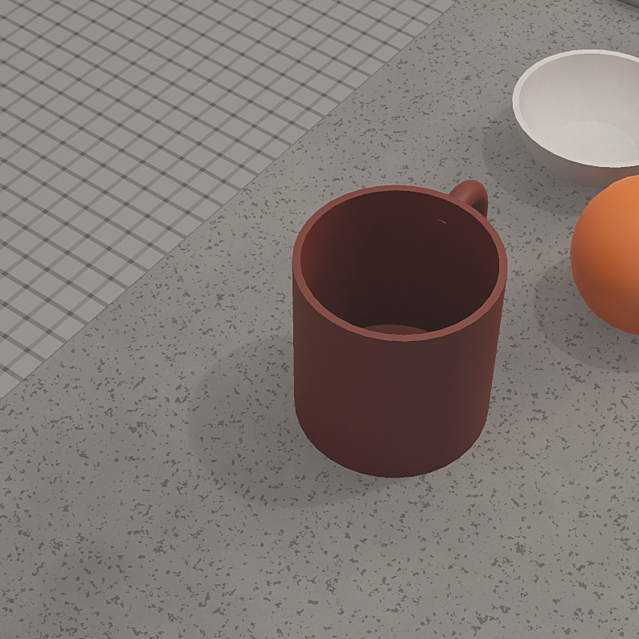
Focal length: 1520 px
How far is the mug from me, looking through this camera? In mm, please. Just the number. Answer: 628
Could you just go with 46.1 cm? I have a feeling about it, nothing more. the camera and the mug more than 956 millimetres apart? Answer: no
